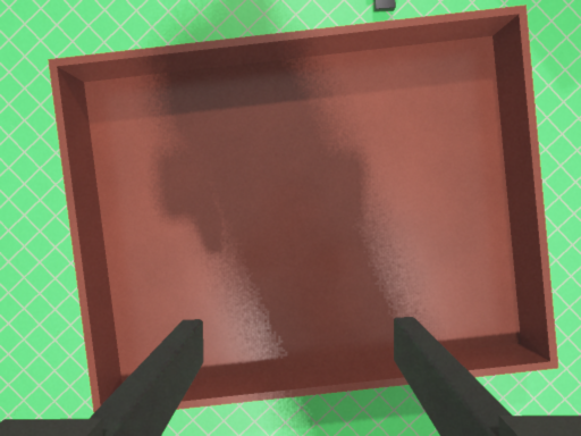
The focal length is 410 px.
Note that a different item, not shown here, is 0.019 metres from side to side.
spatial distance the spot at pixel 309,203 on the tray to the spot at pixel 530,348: 0.154 metres
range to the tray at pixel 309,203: 0.248 metres
